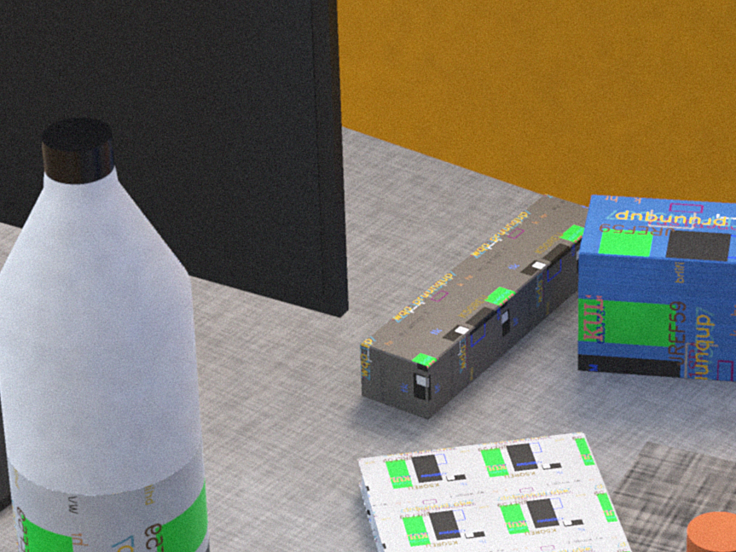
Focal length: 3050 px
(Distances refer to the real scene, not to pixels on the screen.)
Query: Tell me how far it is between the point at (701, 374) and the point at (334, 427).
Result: 20cm
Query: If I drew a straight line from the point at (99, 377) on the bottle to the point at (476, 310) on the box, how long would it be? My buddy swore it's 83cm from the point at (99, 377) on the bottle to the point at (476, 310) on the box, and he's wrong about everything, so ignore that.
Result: 41cm
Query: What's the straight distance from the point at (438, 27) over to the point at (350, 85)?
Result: 11cm
